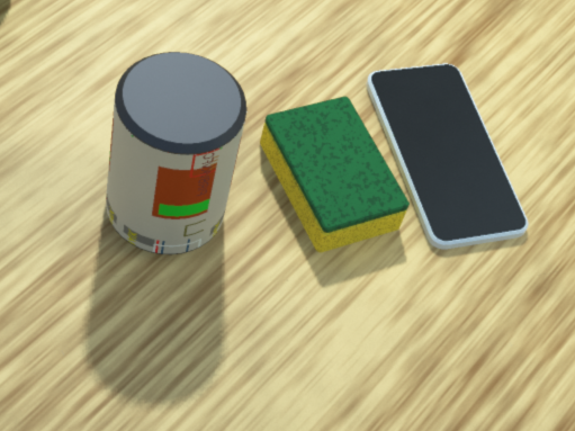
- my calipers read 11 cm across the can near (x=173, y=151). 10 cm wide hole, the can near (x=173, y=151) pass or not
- no
